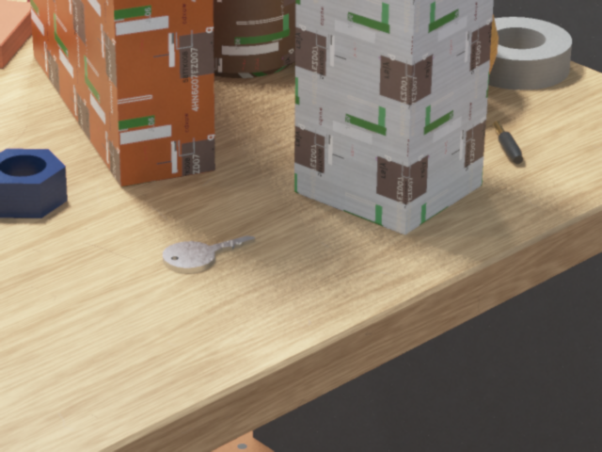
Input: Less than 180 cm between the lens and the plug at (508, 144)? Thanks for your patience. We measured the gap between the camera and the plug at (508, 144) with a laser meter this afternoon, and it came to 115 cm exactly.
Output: yes
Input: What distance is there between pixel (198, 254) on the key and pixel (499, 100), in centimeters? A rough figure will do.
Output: around 27 cm
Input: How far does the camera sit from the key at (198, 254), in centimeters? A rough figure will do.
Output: around 105 cm
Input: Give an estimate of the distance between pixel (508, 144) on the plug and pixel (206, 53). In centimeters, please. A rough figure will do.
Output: around 19 cm
